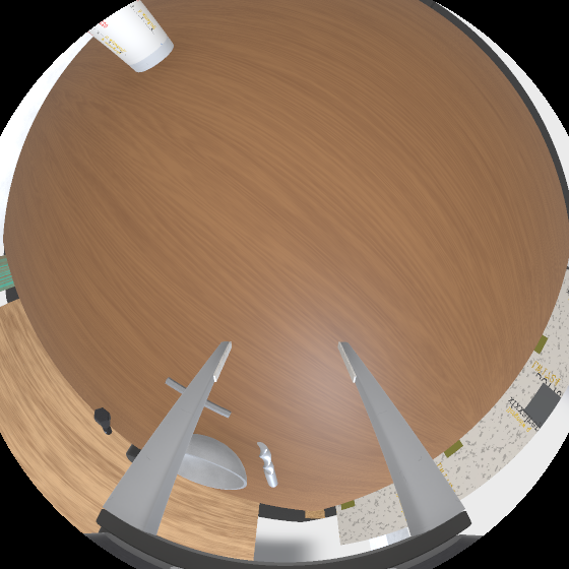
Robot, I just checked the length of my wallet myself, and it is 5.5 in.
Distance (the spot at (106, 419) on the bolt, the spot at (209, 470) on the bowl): 6.6 in.
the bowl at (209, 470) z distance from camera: 5.9 in.
